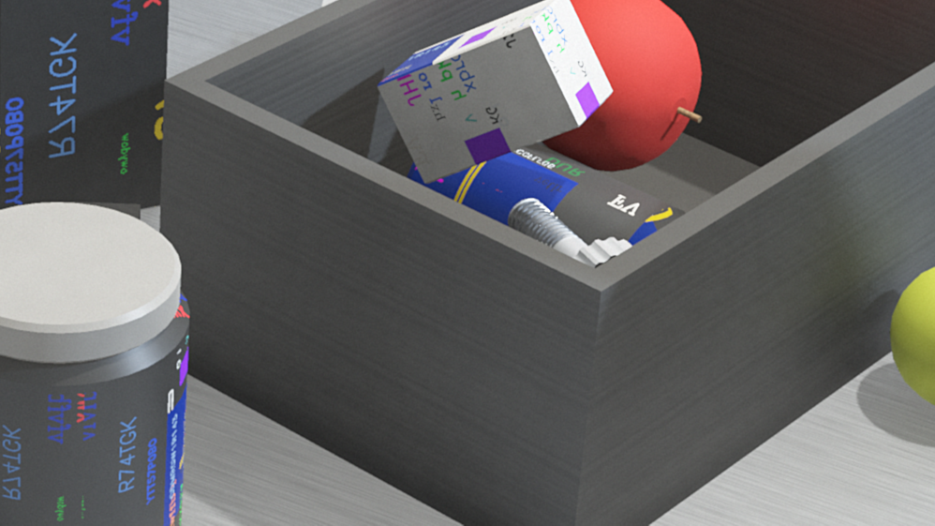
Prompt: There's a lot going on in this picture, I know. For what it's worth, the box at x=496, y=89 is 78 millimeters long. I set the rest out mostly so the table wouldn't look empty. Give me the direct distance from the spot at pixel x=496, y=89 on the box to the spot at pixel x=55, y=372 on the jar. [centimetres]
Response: 23 centimetres

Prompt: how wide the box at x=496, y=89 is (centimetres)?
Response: 4.9 centimetres

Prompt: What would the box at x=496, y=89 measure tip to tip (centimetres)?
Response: 7.8 centimetres

